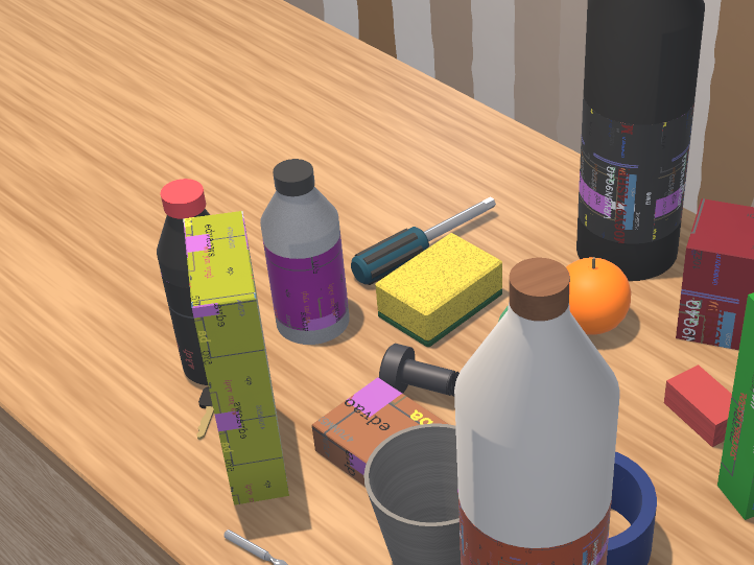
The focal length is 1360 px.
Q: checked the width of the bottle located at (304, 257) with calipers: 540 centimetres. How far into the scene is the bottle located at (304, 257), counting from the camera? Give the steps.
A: 540 centimetres can't be right, so I'll go by the picture.
Actual span ≈ 5.8 cm
Edges: (265, 257), (340, 245)
Span in pixels = √((340 - 265)² + (257 - 245)²) = 76 px
Distance = focal length · actual span / span in pixels = 1360 · 5.8 / 76 = 103.8 cm
